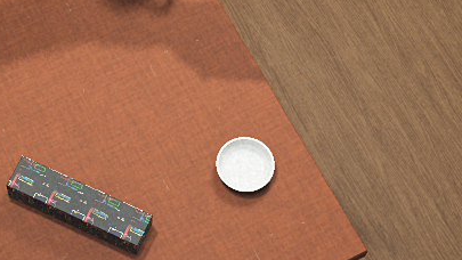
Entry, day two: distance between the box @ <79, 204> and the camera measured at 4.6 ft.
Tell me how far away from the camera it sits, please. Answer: 4.6 ft
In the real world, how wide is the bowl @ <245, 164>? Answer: Roughly 0.2 ft
